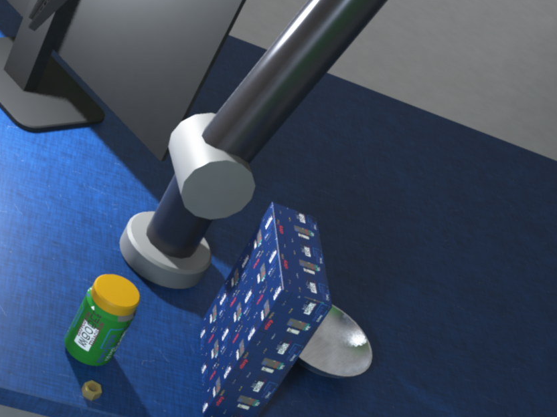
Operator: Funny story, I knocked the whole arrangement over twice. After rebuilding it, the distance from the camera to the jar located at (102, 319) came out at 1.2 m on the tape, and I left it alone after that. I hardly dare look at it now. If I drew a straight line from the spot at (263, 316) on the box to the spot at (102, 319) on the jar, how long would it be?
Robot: I get 0.18 m.
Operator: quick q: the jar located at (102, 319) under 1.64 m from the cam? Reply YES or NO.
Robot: YES.
